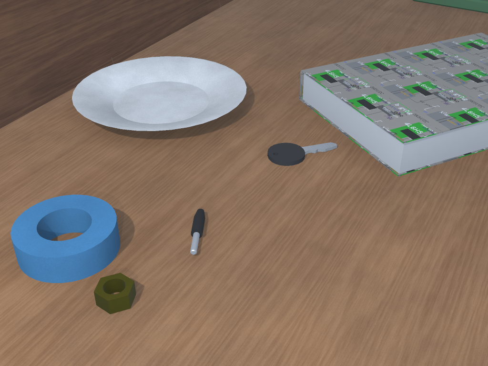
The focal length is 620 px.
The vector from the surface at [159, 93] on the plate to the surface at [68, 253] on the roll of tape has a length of 0.238m.
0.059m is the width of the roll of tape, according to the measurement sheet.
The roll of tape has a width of 0.059m.
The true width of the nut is 0.022m.
